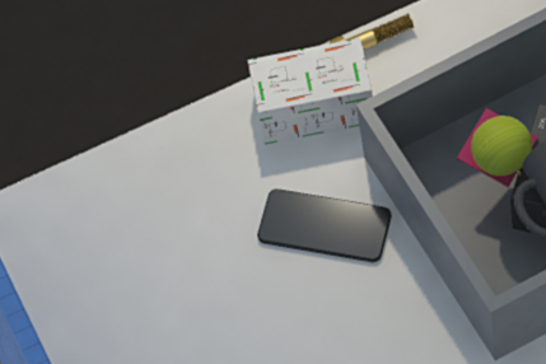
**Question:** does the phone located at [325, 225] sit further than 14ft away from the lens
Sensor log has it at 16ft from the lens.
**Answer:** Yes.

